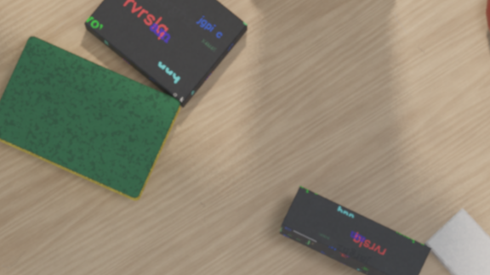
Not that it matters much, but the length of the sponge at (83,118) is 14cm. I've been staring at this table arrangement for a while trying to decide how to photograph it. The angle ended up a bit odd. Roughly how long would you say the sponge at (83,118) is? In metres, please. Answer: 0.14 metres.
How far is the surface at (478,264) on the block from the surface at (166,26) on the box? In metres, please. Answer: 0.33 metres.
